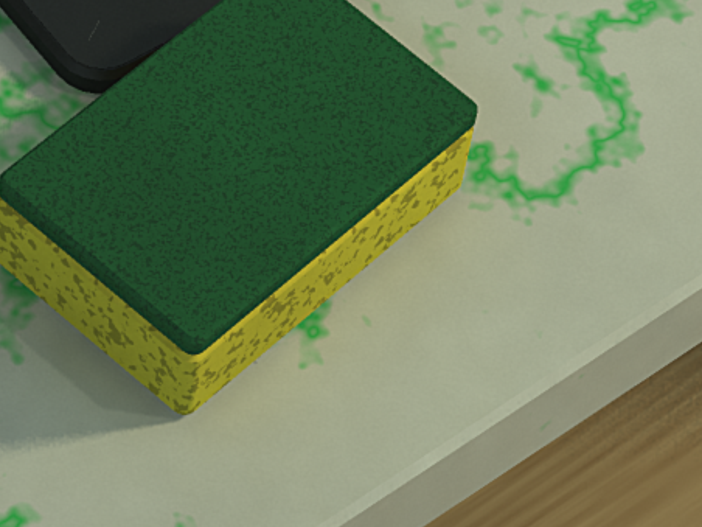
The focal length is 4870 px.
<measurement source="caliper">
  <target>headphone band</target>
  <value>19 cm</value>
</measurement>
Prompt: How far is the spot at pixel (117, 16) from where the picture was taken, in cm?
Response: 106.4 cm.

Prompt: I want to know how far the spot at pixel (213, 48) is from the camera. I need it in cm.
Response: 103.5 cm.

